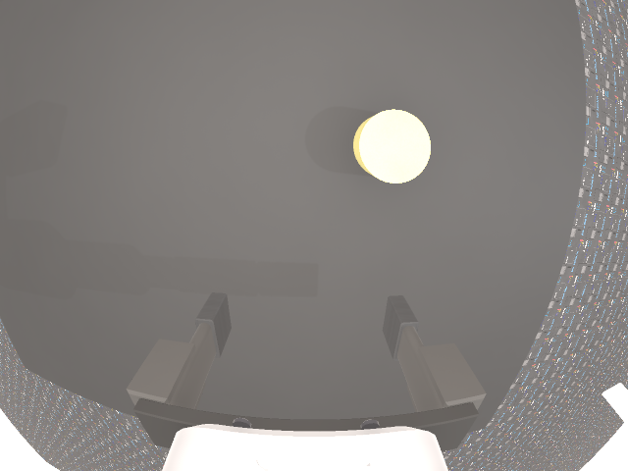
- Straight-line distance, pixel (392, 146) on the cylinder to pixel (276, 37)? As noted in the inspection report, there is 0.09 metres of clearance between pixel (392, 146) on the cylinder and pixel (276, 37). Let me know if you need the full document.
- 0.09 metres.
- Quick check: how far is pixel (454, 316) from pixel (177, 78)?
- 0.244 metres.
